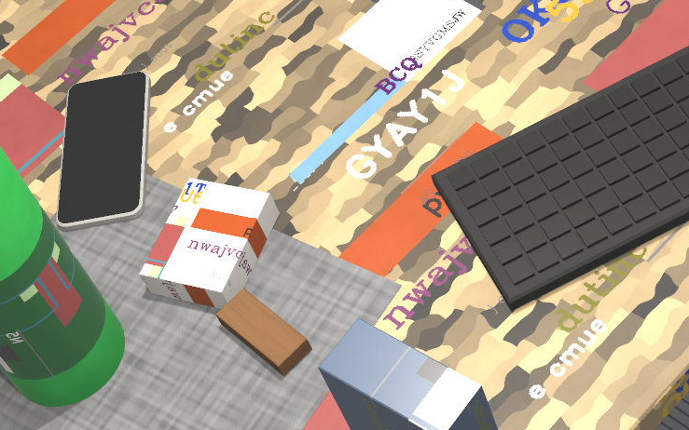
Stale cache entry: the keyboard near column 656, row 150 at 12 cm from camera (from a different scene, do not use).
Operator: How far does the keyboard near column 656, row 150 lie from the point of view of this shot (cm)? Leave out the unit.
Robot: 117.1
